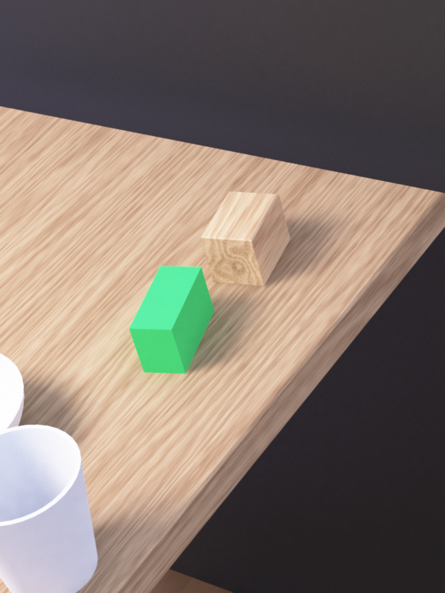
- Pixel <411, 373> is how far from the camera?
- 1.62 m
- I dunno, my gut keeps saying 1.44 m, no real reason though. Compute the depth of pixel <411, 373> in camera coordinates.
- 1.62 m
